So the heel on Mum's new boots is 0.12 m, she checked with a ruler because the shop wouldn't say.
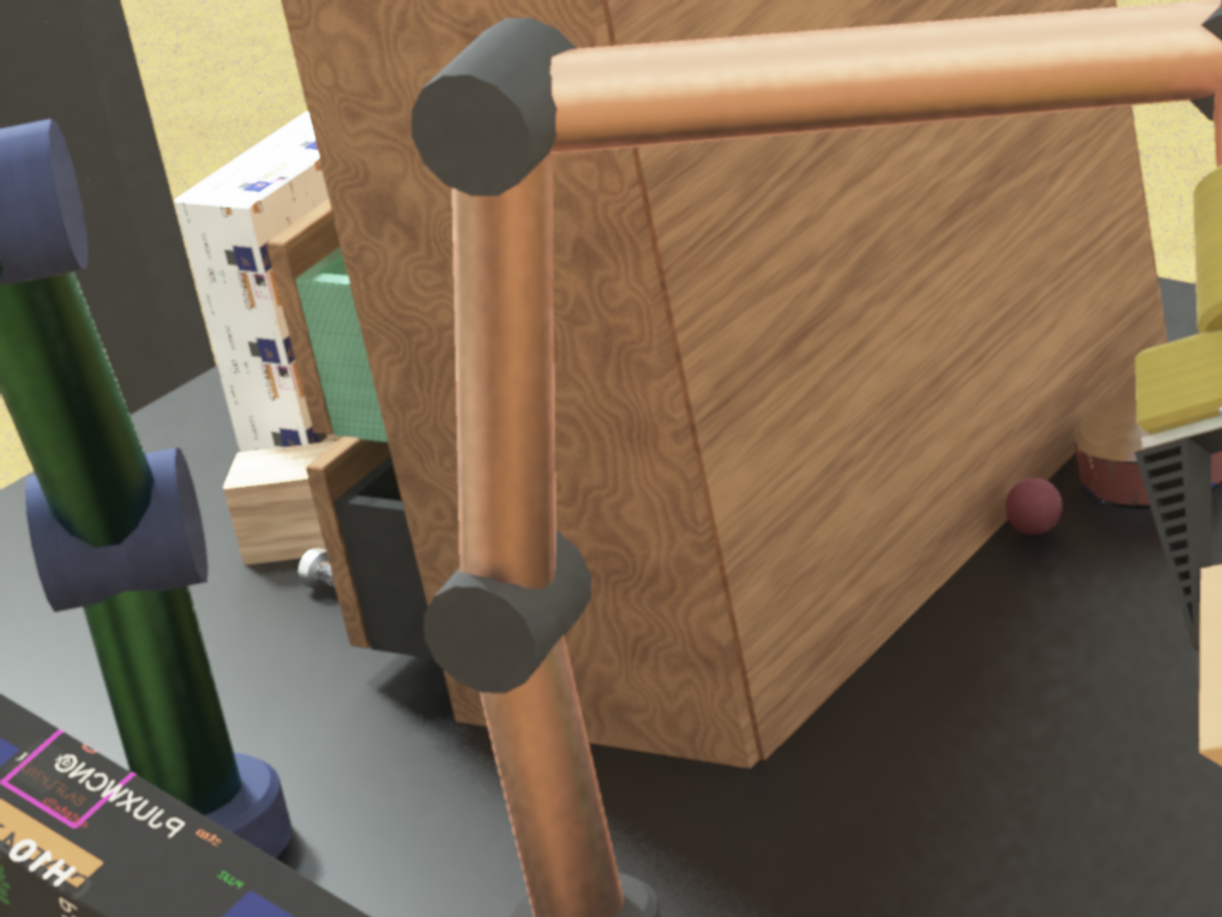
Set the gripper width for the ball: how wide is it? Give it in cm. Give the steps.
Depth ≈ 229.9 cm
Opposite edges: (1005, 506), (1061, 506)
Size in pixels = 1061 - 1005 = 56 px
Focal length ≈ 4310 px
Physical size = depth * size in pixels / focal length = 229.9 * 56 / 4310 = 3.0 cm
